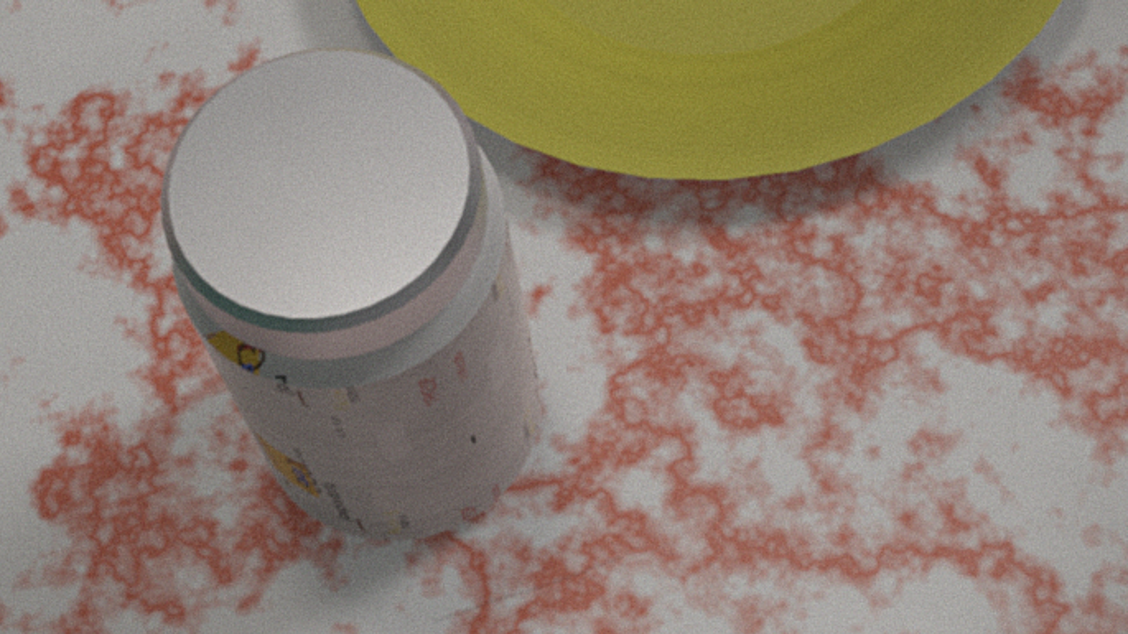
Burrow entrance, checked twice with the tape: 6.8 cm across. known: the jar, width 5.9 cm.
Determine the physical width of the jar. 5.9 cm.
